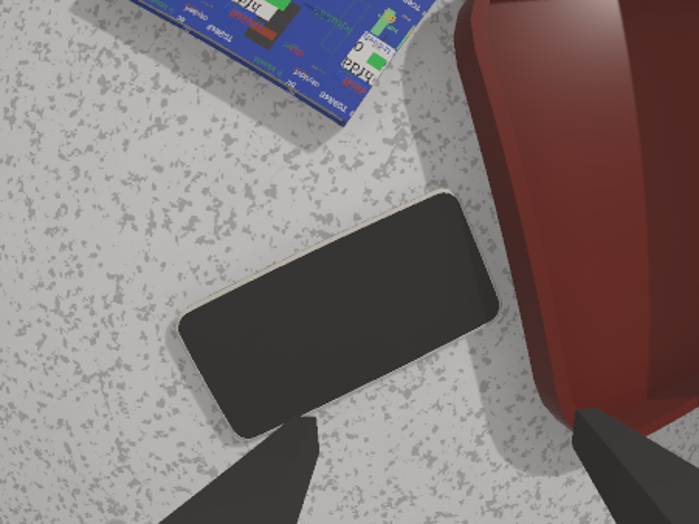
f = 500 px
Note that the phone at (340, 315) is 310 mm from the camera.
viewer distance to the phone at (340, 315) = 310 mm.
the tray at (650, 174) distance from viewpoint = 335 mm.
